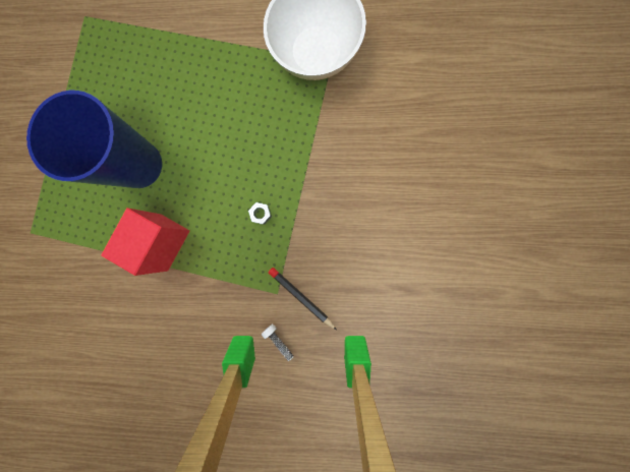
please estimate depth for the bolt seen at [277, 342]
27.8 cm

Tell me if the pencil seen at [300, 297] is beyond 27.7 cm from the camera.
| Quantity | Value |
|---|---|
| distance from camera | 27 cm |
nope

